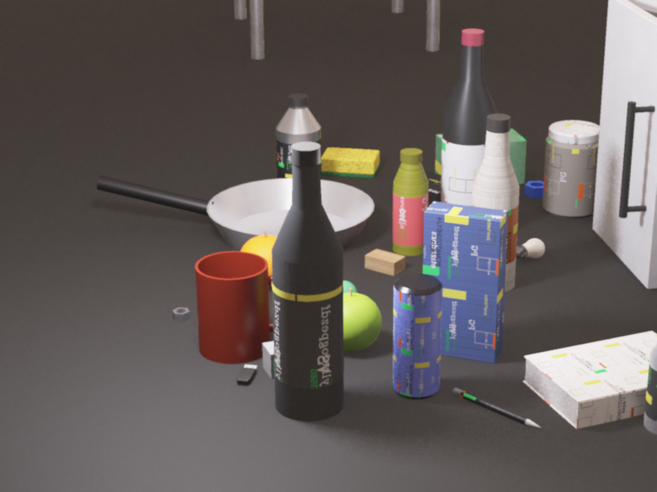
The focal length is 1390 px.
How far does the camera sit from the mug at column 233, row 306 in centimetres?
160 cm
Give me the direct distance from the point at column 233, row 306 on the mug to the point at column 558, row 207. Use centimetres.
65 cm
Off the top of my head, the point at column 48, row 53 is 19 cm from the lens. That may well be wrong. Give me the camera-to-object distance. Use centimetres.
299 cm
